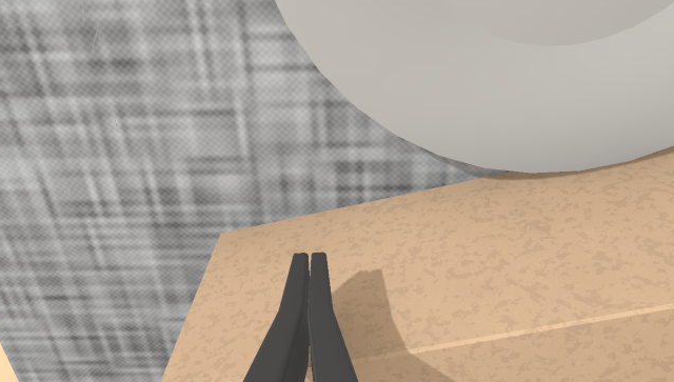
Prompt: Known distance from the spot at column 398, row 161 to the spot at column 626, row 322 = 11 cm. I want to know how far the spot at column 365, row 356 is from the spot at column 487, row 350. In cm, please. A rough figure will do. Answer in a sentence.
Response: The vector from the spot at column 365, row 356 to the spot at column 487, row 350 has a length of 4 cm.

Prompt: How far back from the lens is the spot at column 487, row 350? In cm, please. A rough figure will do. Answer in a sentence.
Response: The range from the camera to the spot at column 487, row 350 is 16 cm.

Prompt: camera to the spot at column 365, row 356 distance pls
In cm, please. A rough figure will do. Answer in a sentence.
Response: The spot at column 365, row 356 is at a depth of 17 cm.

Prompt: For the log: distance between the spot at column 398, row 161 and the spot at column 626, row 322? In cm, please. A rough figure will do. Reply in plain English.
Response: Straight-line distance, the spot at column 398, row 161 to the spot at column 626, row 322: 11 cm.

